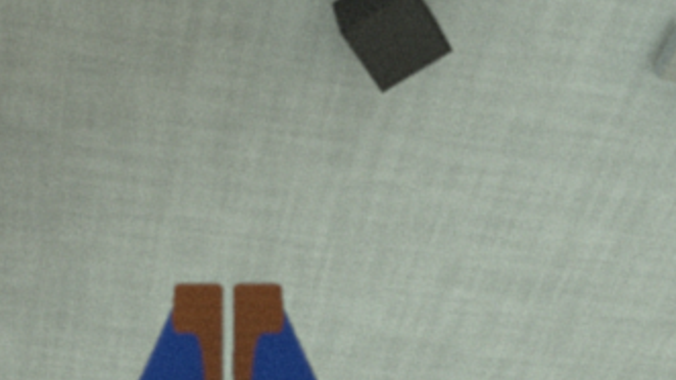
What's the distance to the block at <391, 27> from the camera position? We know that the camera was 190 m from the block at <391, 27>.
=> That 190 m doesn't fit this picture. I'd estimate 190mm.
